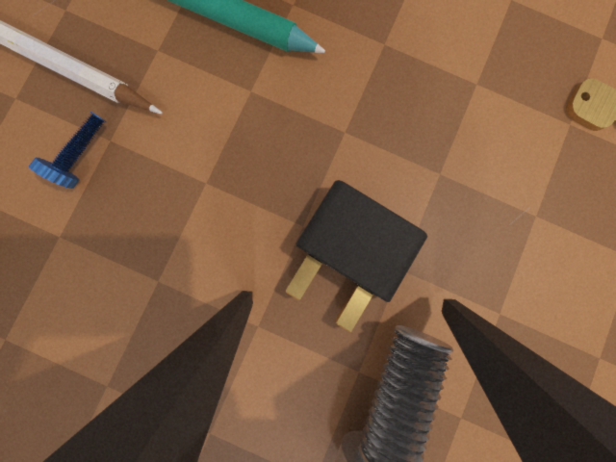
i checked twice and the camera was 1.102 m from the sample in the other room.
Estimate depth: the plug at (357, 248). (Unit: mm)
98
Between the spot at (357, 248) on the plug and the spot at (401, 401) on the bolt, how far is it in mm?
50
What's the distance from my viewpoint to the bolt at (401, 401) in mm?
86
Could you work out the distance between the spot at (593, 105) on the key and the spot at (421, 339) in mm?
126
